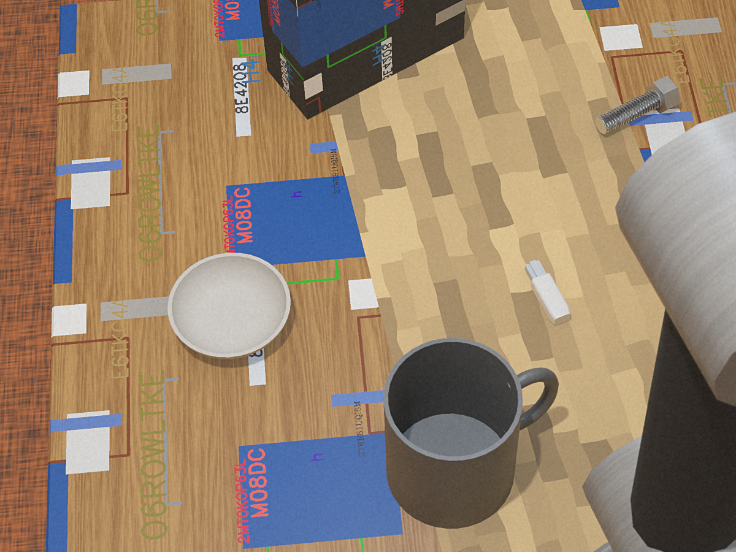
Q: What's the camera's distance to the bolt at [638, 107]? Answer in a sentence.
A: In camera coordinates, the bolt at [638, 107] has a depth of 1.276m.
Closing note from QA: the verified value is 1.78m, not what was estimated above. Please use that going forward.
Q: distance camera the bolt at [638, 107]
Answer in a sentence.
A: The bolt at [638, 107] is at a depth of 1.78m.
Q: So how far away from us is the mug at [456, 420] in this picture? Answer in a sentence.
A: Measured from the camera, the mug at [456, 420] is 1.594m away.
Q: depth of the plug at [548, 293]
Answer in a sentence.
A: The range from the camera to the plug at [548, 293] is 1.659m.
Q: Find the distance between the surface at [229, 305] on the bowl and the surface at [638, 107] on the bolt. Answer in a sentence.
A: The direct distance between the surface at [229, 305] on the bowl and the surface at [638, 107] on the bolt works out to 0.515m.
